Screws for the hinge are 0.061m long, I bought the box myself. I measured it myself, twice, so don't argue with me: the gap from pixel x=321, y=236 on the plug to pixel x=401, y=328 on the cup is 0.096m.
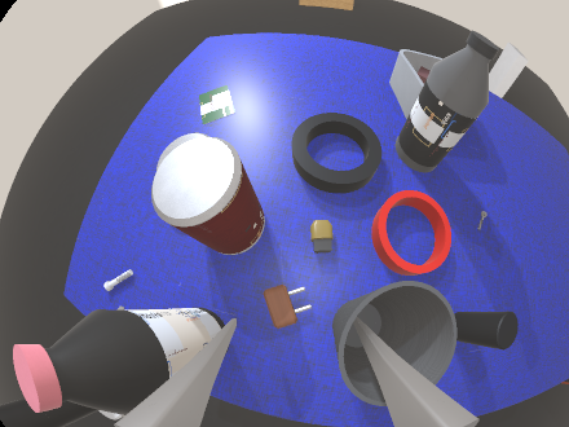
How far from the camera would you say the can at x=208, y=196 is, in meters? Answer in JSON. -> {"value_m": 0.112}
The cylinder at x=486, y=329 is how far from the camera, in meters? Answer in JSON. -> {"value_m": 0.097}
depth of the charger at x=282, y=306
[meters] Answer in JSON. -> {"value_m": 0.161}
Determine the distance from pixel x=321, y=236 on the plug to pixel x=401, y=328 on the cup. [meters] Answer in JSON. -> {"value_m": 0.096}
